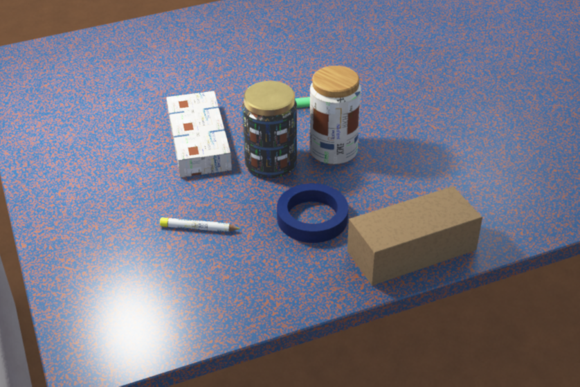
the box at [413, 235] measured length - 187mm
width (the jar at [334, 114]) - 76mm
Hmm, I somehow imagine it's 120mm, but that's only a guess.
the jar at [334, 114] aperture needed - 76mm
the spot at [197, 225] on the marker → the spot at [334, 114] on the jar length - 274mm
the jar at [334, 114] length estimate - 159mm
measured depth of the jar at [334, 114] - 1330mm
